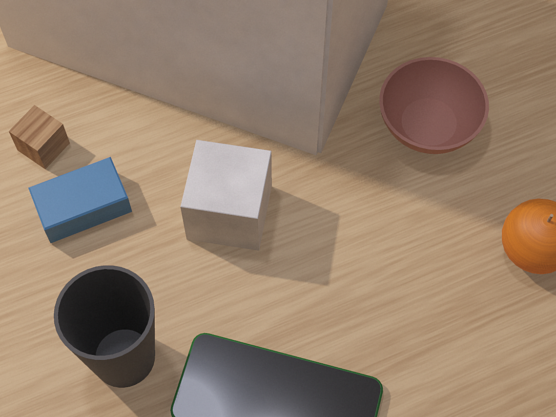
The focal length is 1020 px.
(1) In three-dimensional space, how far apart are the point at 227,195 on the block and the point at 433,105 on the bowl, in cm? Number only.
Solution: 22.3
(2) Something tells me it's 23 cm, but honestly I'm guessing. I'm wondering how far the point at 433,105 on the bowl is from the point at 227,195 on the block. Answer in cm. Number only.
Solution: 22.3
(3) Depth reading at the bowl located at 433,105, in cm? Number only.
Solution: 90.7
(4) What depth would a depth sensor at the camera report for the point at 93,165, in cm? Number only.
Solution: 85.1
